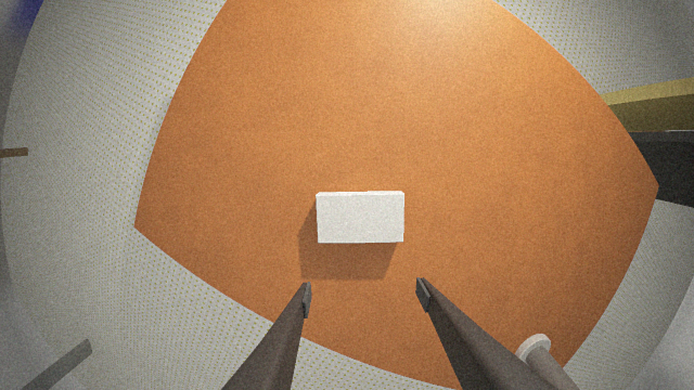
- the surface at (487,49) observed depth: 33 cm.
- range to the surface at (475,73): 34 cm.
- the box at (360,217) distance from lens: 35 cm.
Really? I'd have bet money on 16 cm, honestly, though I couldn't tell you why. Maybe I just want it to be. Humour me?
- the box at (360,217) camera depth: 35 cm.
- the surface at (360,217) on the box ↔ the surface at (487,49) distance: 33 cm.
